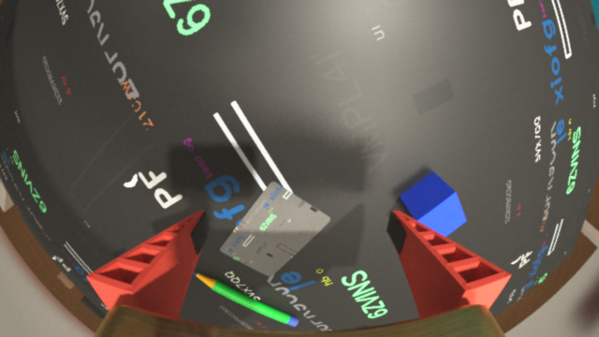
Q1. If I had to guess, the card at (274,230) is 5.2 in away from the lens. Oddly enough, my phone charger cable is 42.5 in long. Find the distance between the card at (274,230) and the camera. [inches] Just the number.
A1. 7

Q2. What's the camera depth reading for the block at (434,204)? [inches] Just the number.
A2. 5.3

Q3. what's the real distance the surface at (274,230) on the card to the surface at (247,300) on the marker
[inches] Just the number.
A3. 3.8

